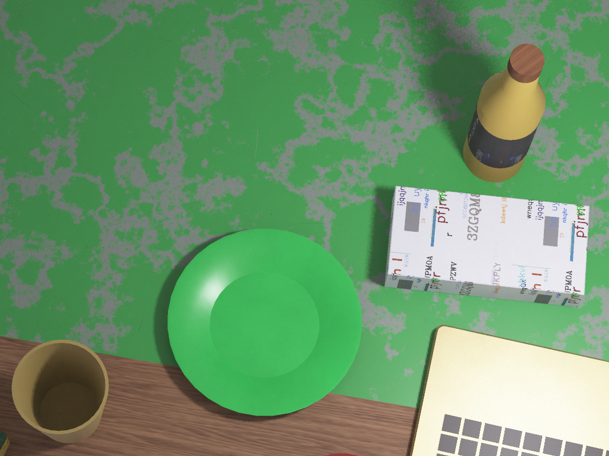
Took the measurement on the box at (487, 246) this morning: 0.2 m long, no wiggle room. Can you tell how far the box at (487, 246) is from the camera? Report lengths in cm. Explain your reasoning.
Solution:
Actual span = 20.0 cm (given)
Edge pixels: (389, 236), (586, 256)
Span in pixels = √((586 − 389)² + (256 − 236)²) = 198 px
Focal length ≈ 1920 px
Depth = focal length × actual span ÷ span in pixels = 1920 × 20.0 ÷ 198 = 193.9 cm
